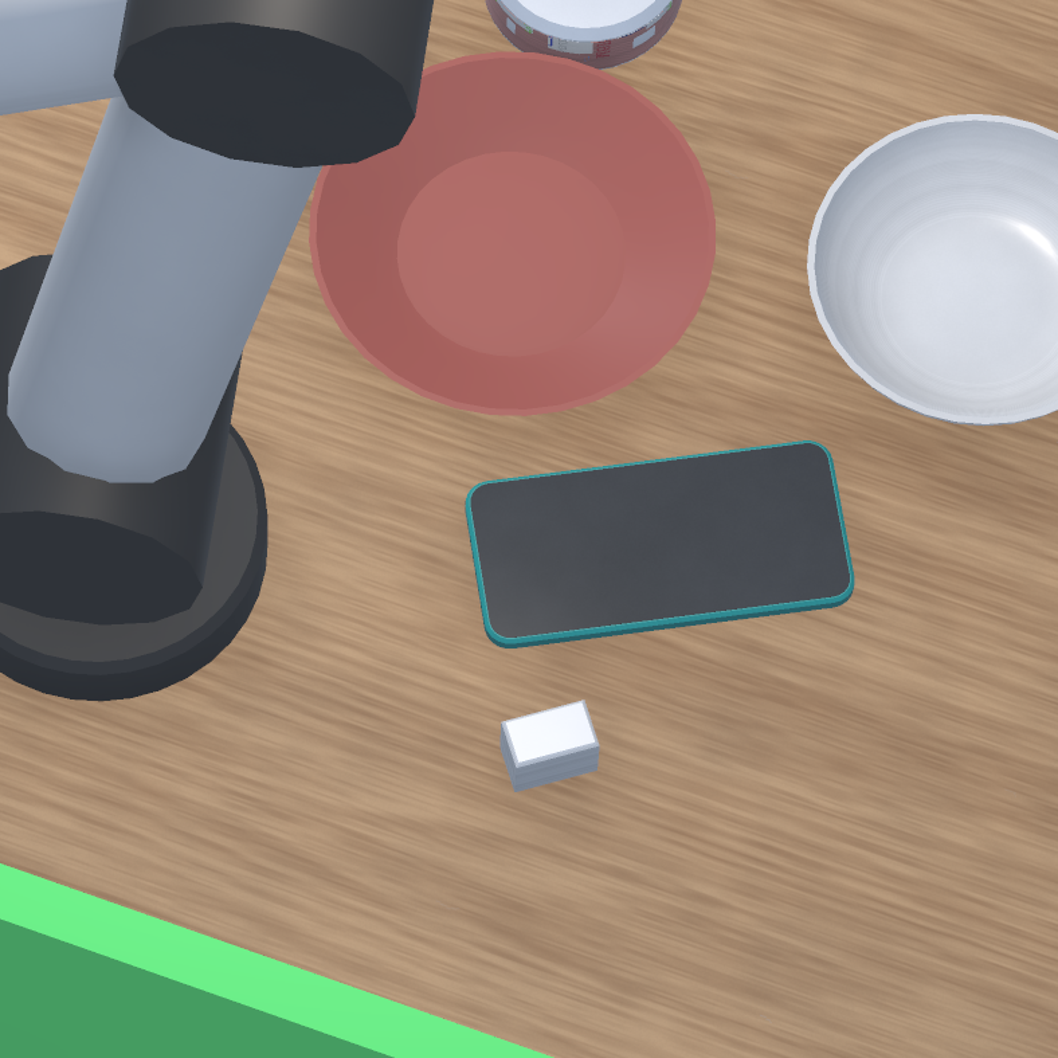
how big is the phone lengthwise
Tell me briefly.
I'd say 0.15 m.
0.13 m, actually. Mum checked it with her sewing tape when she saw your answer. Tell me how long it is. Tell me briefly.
According to the information above, 0.13 m.
